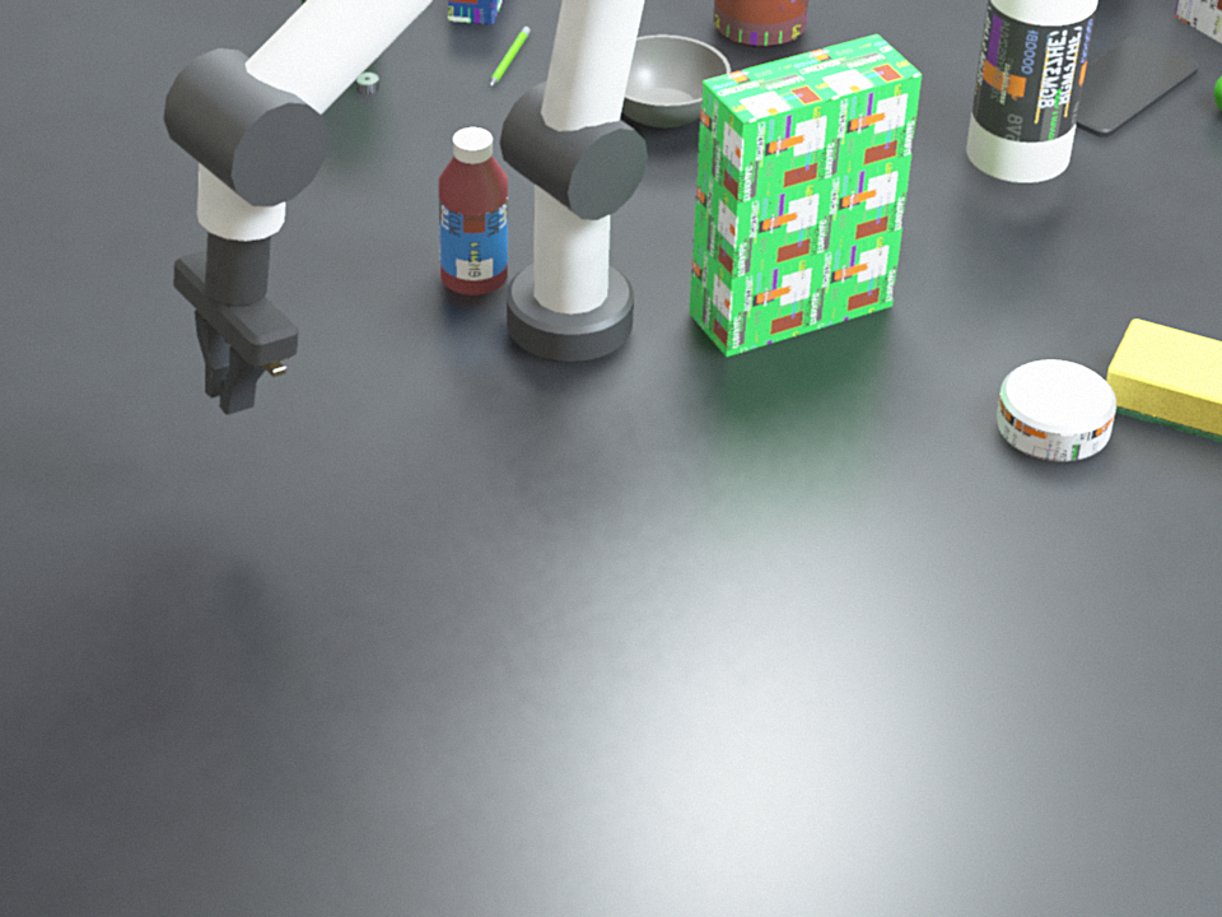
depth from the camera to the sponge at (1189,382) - 1.89m
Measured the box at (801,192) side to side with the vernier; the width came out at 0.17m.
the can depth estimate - 1.91m
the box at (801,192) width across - 0.17m
